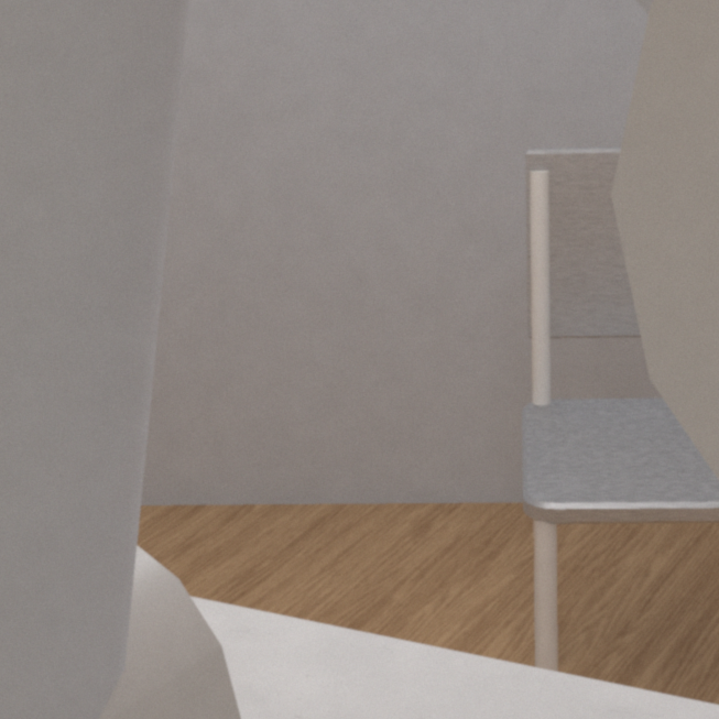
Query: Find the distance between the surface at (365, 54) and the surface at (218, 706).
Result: around 266.6cm
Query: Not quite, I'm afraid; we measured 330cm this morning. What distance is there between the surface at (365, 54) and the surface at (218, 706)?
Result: 330cm
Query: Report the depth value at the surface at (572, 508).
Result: around 265cm
